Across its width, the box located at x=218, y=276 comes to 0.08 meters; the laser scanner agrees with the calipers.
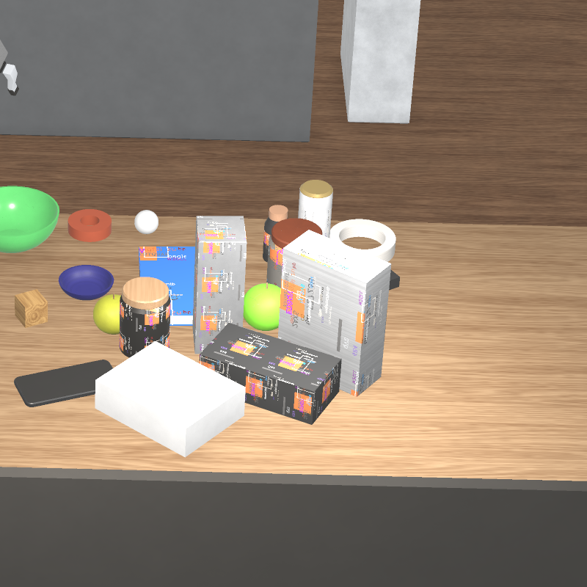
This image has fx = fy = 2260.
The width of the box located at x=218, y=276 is 0.08 meters.
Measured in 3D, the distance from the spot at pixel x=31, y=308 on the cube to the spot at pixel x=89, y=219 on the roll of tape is 0.33 meters.
